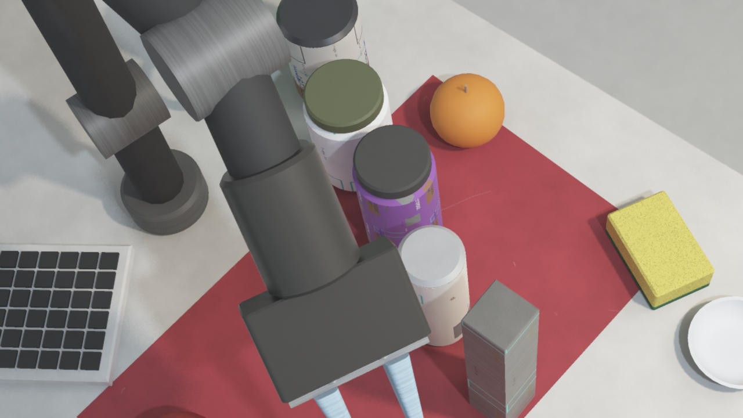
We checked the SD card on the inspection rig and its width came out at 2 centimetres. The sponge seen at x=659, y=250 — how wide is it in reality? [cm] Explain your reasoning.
Distance ≈ 99.9 cm
Edge pixels: (627, 268), (690, 231)
Size in the image = sqrt((690 - 627)^2 + (268 - 231)^2) = 73 px
Focal length ≈ 1180 px
Real size = distance * size in the image / focal length = 99.9 * 73 / 1180 = 6.2 cm
